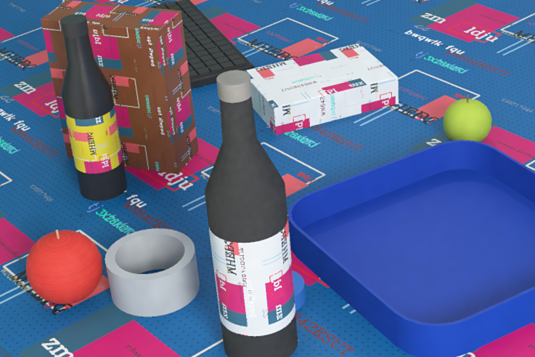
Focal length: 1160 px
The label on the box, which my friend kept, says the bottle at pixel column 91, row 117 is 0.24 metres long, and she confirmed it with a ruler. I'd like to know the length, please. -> 0.24 metres
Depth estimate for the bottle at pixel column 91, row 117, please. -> 1.41 metres
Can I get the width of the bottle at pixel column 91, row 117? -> 0.06 metres
